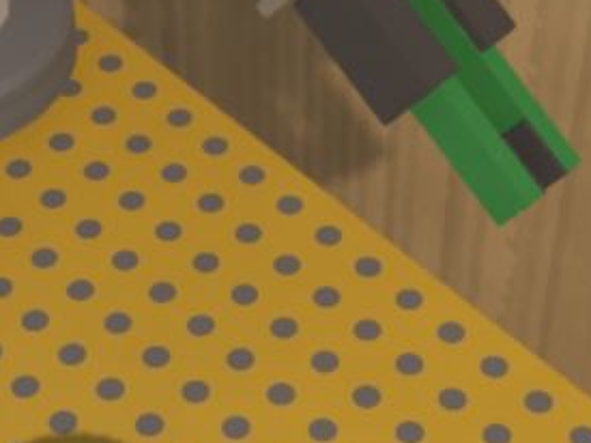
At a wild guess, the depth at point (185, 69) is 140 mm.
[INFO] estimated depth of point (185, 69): 1439 mm
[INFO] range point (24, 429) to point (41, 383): 24 mm
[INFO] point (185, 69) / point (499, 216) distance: 697 mm
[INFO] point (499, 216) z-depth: 767 mm
